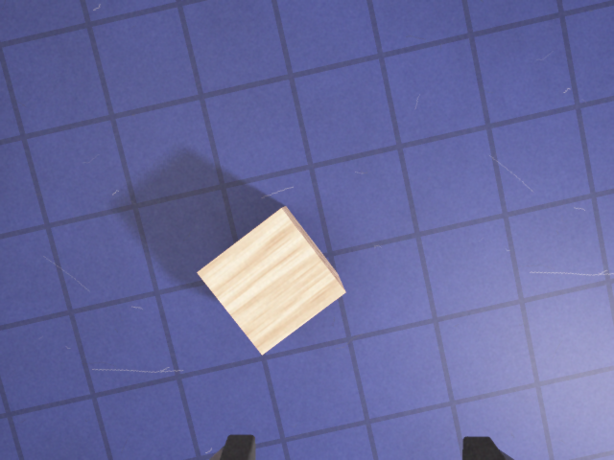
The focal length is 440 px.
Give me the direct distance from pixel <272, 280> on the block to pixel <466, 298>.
12.8 centimetres.

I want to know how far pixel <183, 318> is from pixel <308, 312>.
9.4 centimetres.

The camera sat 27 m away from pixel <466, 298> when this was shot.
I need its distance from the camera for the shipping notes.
I think there's been a mix-up: it looks like 26.9 centimetres, not 27 m.

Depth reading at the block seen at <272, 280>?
21.5 centimetres.

